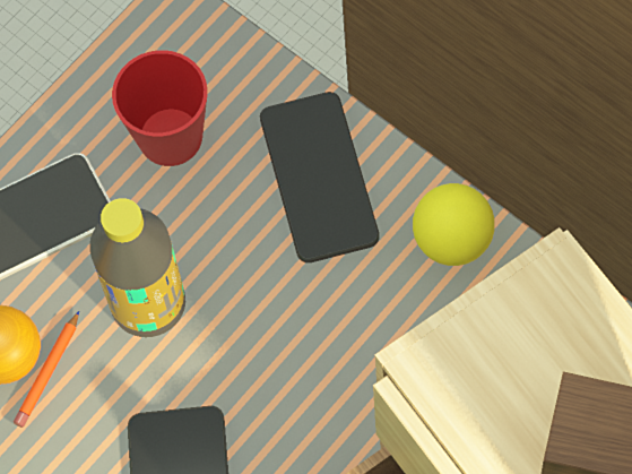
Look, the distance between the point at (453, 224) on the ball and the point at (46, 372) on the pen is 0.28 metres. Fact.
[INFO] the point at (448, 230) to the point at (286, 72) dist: 0.18 metres
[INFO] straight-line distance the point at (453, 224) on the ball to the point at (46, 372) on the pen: 0.28 metres
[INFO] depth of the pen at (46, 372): 1.49 metres
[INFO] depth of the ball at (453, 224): 1.47 metres
